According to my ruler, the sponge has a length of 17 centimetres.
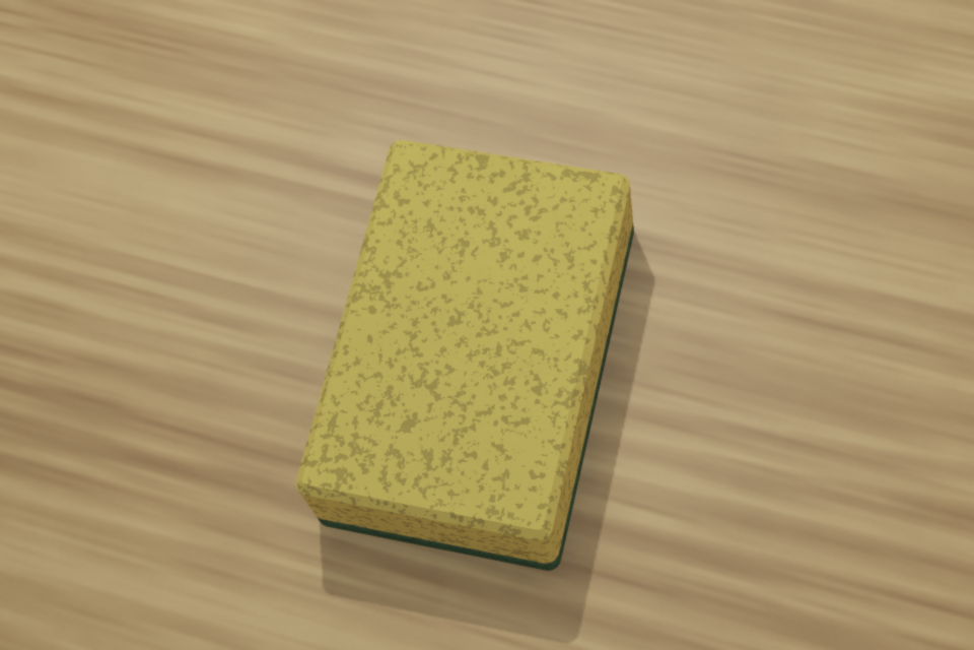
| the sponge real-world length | 17 centimetres |
